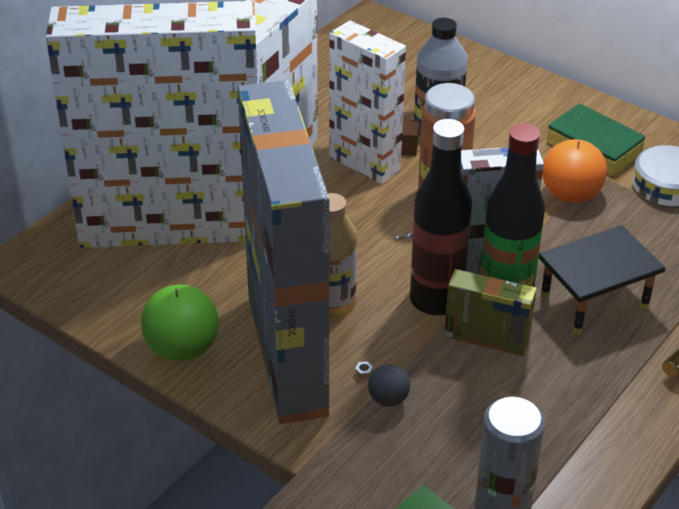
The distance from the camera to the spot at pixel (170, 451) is 2.073 m.
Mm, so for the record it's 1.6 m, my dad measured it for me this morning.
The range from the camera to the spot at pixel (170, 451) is 1.6 m.
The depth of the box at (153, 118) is 1.12 m.
